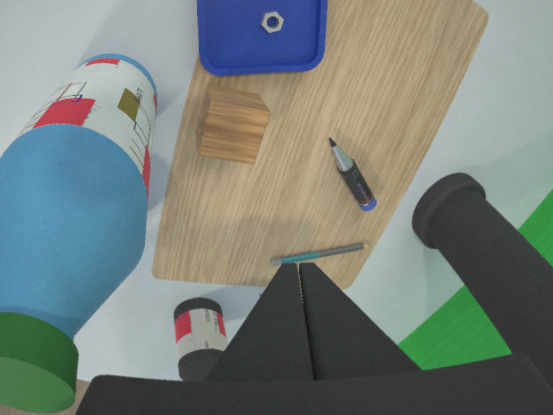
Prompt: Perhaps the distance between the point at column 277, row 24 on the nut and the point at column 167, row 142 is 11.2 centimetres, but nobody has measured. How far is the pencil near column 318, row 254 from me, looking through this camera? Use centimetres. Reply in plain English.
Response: The pencil near column 318, row 254 sits about 35.8 centimetres away.

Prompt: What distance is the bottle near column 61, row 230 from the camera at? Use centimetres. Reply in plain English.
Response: Depth: 9.2 centimetres.

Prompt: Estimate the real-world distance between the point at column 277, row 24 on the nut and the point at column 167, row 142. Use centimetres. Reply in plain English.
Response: They're about 11.4 centimetres apart.

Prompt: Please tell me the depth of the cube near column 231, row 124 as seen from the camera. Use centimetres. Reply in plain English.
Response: 22.4 centimetres from the camera.

